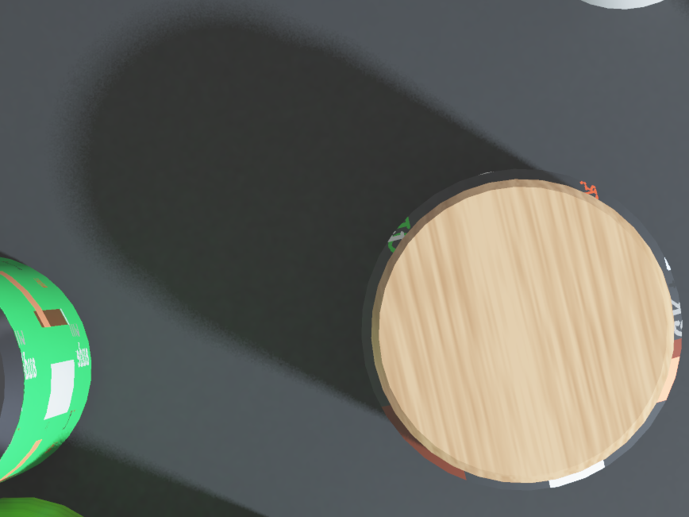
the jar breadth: 8 cm
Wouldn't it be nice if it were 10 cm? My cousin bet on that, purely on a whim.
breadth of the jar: 8 cm
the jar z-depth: 67 cm
